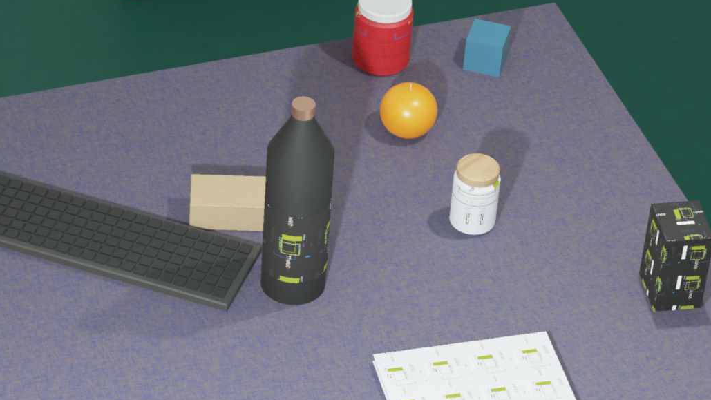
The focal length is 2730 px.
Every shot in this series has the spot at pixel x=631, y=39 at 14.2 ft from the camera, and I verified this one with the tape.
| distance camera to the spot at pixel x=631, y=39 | 14.2 ft |
